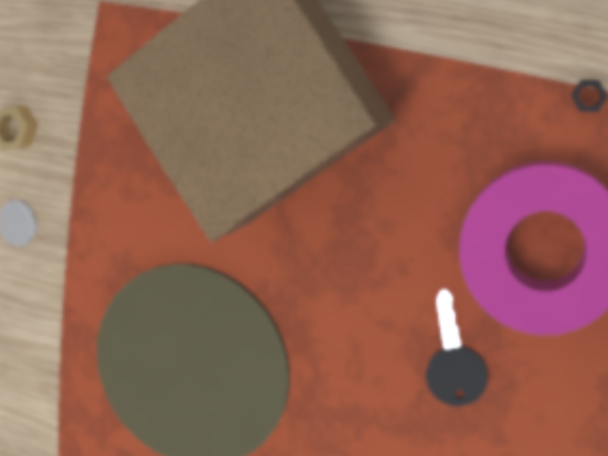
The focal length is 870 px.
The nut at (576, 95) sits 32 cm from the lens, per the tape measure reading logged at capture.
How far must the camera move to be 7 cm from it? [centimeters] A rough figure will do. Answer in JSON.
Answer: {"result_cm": 25}
